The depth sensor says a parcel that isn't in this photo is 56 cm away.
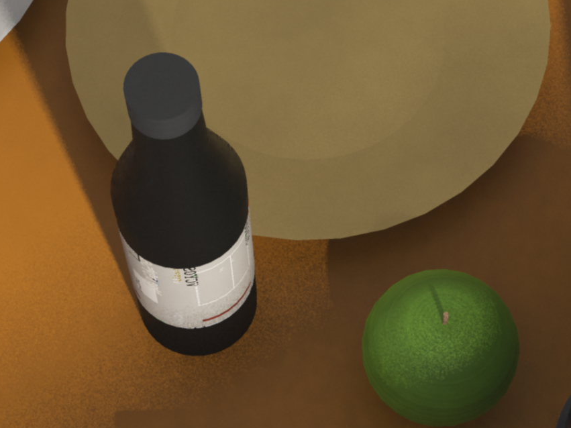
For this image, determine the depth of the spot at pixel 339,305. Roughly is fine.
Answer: About 92 cm.
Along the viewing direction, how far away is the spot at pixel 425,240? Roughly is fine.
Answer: About 93 cm.
